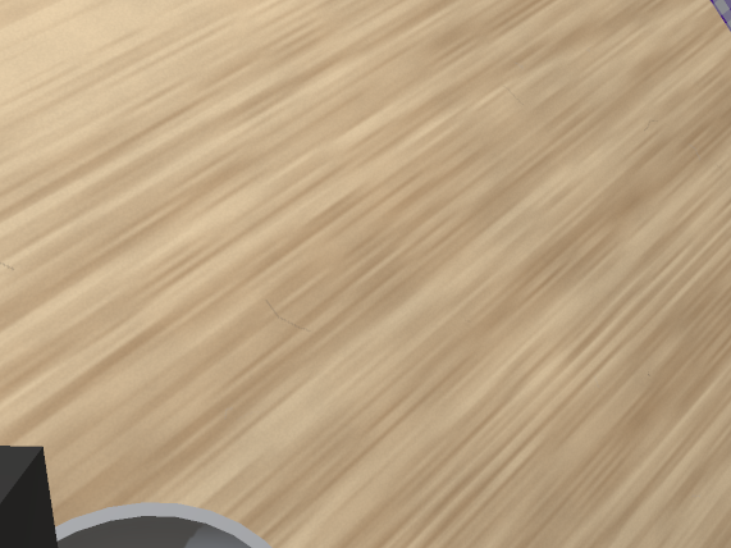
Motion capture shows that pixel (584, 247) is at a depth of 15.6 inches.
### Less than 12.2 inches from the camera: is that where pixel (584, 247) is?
no

